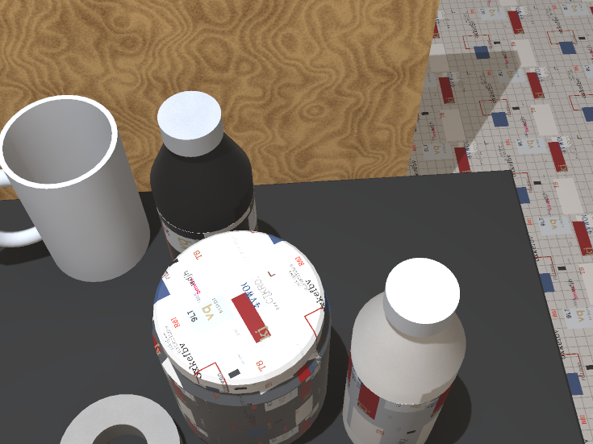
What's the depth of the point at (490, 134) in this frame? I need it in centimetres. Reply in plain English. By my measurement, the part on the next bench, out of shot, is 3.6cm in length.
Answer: Along the camera's viewing axis, the point at (490, 134) is 141.9cm out.
